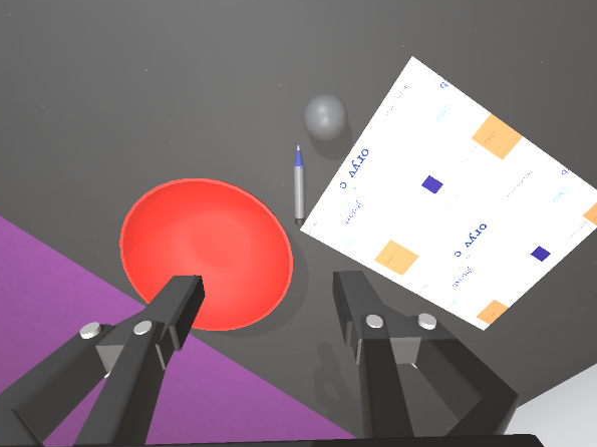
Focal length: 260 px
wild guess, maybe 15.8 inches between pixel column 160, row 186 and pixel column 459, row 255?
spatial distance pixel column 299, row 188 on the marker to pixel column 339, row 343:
9.4 inches
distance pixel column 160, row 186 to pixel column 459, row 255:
13.7 inches
